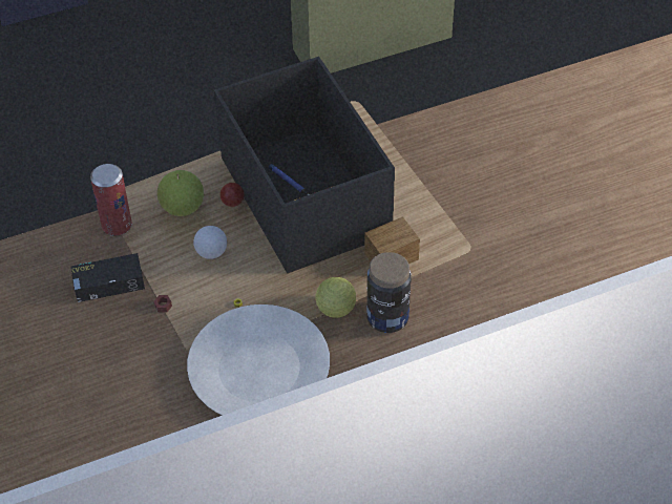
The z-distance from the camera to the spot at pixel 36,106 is 3.5 m.
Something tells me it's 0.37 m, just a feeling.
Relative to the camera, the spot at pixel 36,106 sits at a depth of 3.5 m.
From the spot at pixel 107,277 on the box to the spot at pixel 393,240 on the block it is 0.48 m.
